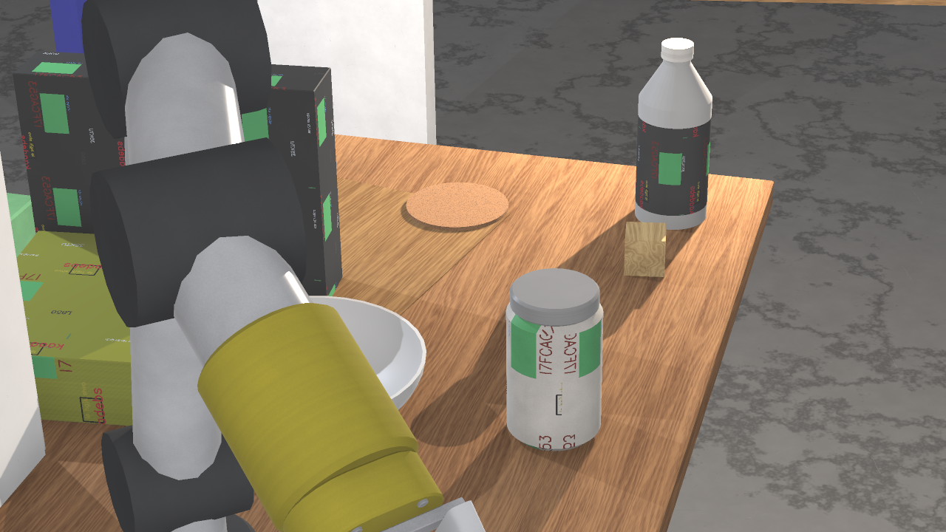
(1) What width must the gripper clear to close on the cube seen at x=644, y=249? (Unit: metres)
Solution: 0.04 m
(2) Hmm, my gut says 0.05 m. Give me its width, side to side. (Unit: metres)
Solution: 0.04 m
